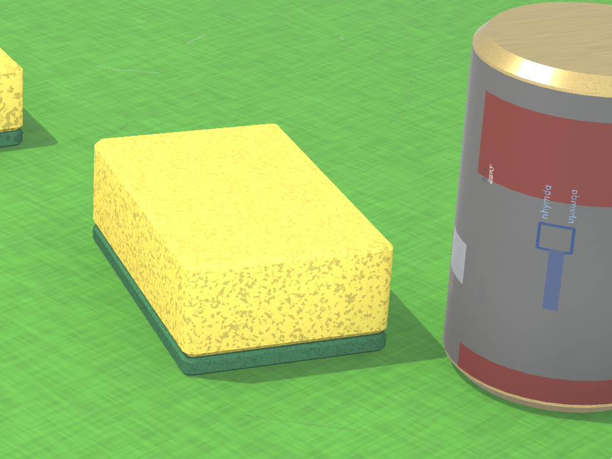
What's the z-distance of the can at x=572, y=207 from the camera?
around 60.1 centimetres
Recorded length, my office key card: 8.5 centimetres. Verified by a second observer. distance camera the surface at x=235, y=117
around 83.8 centimetres
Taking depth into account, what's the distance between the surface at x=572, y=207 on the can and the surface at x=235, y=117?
around 26.3 centimetres
